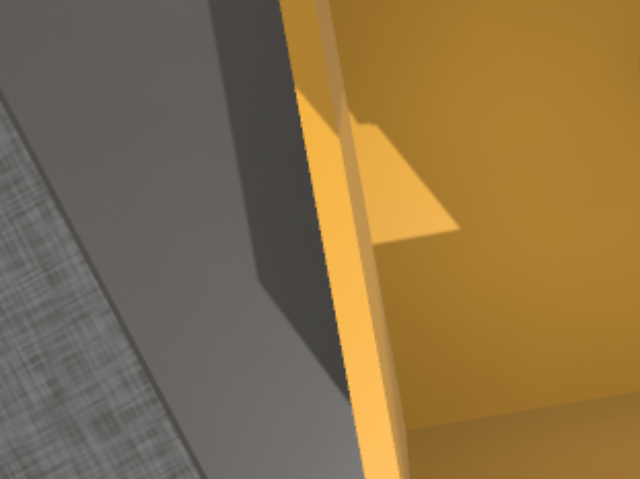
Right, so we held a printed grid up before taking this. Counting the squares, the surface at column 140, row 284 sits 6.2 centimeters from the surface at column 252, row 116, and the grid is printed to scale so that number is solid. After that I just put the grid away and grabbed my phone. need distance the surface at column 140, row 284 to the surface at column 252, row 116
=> 6.2 centimeters.
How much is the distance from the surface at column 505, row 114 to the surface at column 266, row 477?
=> ~13.3 centimeters.
